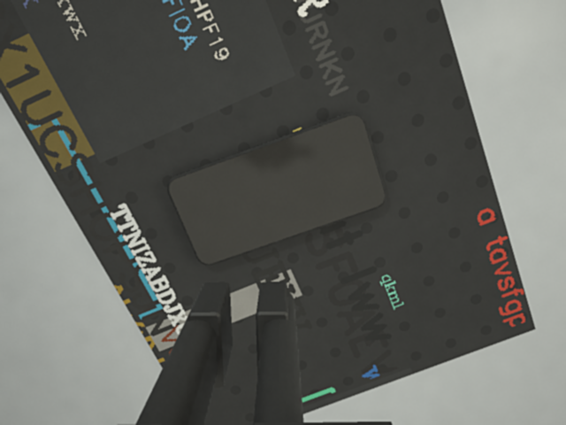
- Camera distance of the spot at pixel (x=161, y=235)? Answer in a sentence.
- The distance between the lens and the spot at pixel (x=161, y=235) is 27.9 cm.
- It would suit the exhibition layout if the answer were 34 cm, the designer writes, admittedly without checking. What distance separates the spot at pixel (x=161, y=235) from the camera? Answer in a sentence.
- The spot at pixel (x=161, y=235) sits 27.9 cm from the camera.
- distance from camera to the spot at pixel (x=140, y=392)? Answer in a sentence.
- The scene depth at the spot at pixel (x=140, y=392) is 31.4 cm.
